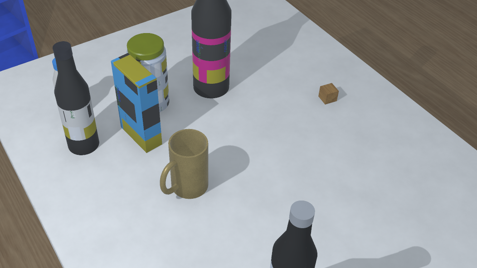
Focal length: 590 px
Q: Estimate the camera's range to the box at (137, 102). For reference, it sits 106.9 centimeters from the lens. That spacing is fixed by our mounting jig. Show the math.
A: Depth ≈ 106.9 cm, as given
No estimate is needed, so the answer is 106.9 cm.
